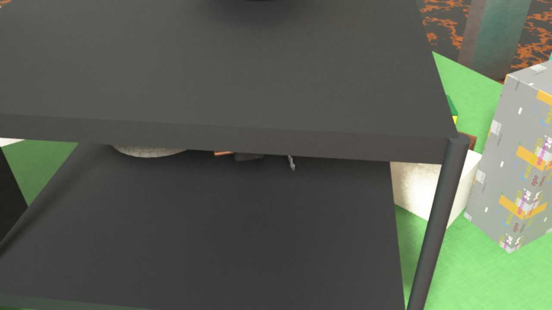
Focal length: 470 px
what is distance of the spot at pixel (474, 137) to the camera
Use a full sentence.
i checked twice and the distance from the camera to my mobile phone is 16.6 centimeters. Relative to the camera, the spot at pixel (474, 137) sits at a depth of 64.1 centimeters.
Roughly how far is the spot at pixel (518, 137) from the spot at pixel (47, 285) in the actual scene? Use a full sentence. The segment joining the spot at pixel (518, 137) and the spot at pixel (47, 285) has a length of 44.2 centimeters.
